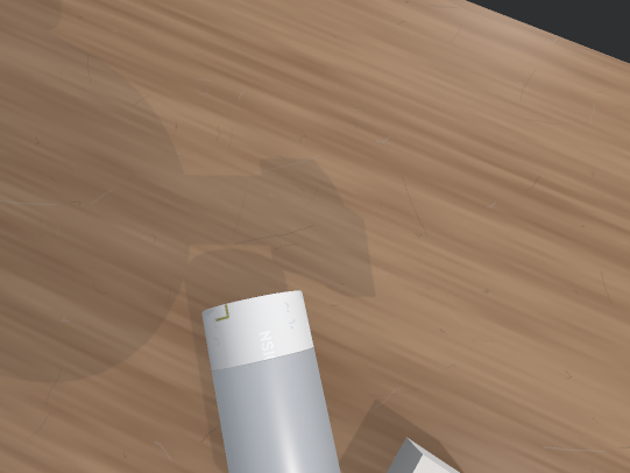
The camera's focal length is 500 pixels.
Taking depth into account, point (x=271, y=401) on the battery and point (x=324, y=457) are 0.9 in apart.
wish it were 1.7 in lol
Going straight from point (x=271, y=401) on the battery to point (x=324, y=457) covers 0.9 in.
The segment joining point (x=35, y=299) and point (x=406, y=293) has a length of 5.3 in.
